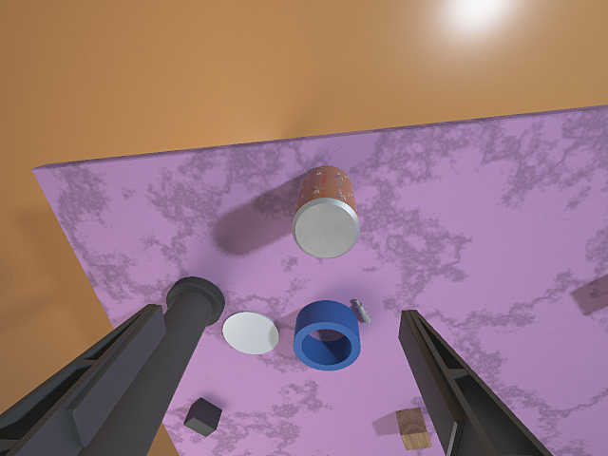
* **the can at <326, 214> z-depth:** 28 centimeters
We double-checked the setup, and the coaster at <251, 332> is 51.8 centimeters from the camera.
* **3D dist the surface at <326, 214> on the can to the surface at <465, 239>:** 24.3 centimeters
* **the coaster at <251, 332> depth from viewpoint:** 51.8 centimeters
